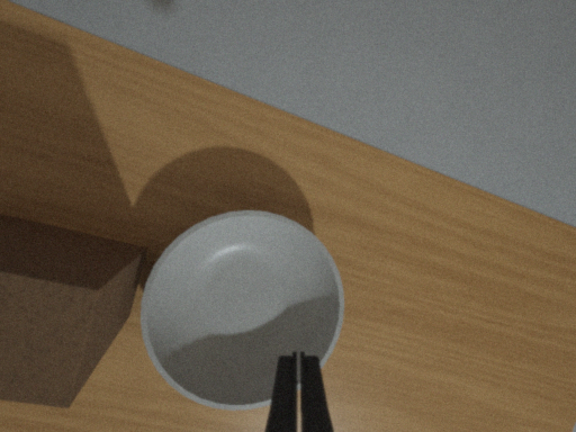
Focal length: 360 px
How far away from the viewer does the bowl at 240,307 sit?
8.9 in

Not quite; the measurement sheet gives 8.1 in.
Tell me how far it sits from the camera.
8.1 in

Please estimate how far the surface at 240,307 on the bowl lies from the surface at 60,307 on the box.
4.3 in

